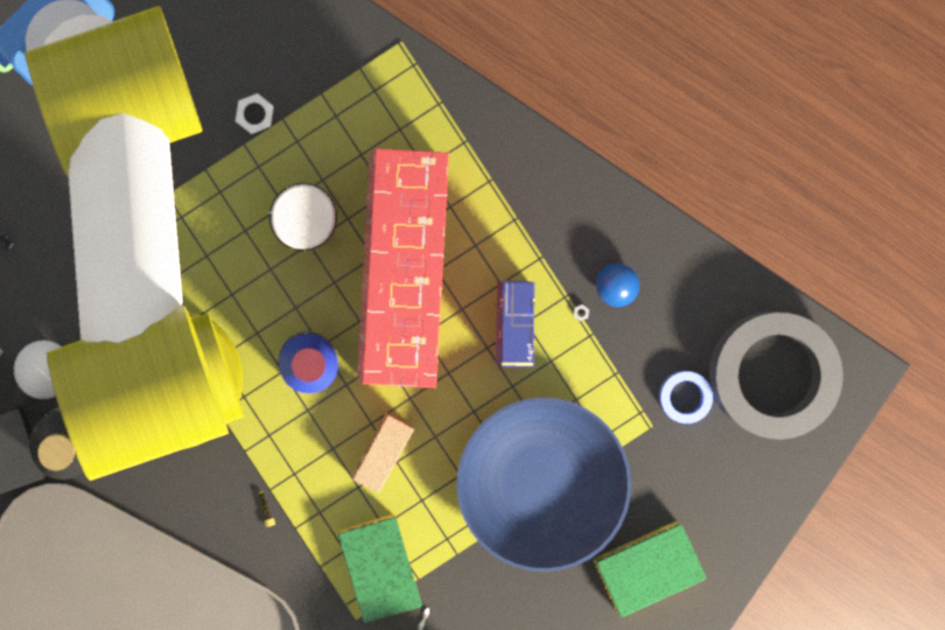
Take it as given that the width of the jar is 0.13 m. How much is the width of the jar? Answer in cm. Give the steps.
True size ≈ 13.0 cm (given)
No estimate is needed, so the answer is 13.0 cm.
